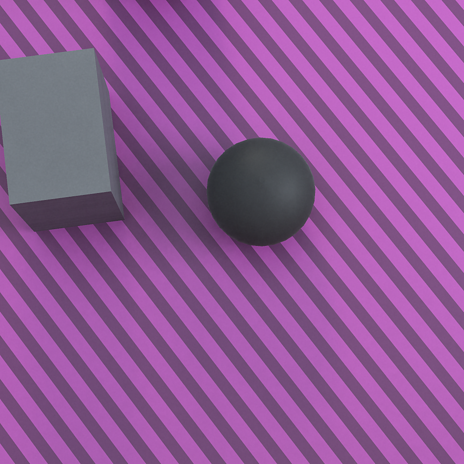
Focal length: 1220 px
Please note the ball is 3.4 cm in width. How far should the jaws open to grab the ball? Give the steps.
Real size = 3.4 cm, as given
There's nothing to calculate: the width is 3.4 cm.
